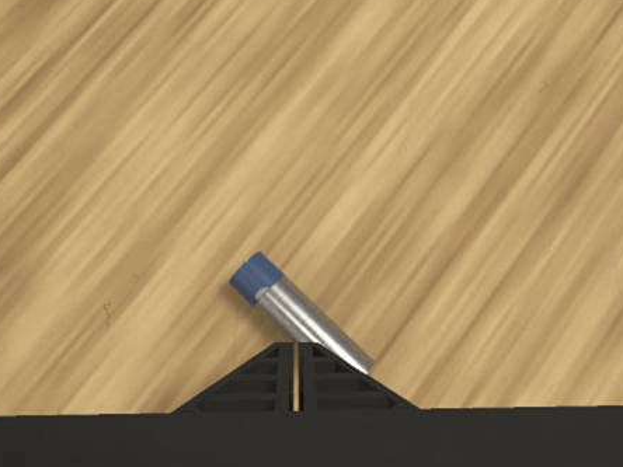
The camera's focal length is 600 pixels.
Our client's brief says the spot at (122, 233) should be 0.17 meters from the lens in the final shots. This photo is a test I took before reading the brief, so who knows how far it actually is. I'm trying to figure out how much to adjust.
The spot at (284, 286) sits 0.18 meters from the camera.
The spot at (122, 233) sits 0.2 meters from the camera.
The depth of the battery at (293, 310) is 0.18 meters.
